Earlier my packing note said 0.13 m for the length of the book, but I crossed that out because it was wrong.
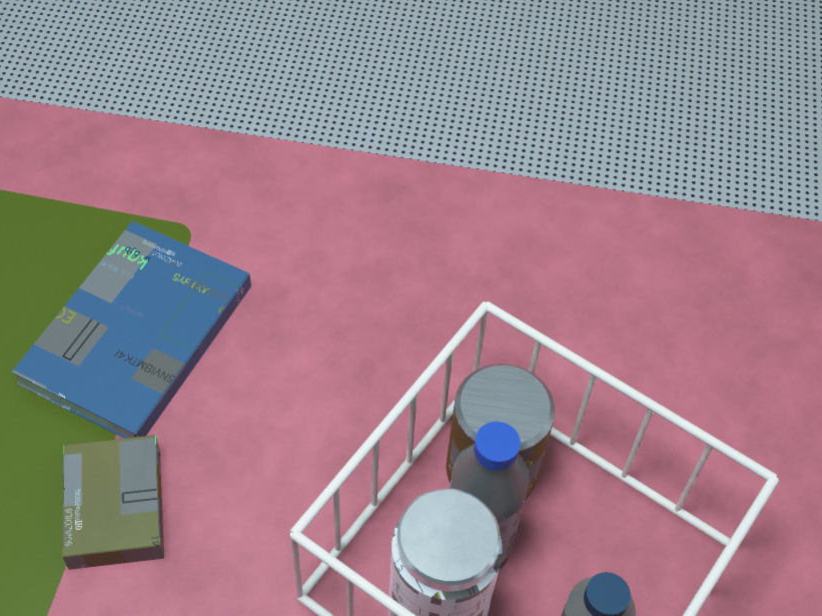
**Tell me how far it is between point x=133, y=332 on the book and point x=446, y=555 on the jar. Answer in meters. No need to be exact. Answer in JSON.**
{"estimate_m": 0.38}

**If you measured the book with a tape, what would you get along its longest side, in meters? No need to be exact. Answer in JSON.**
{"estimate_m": 0.18}

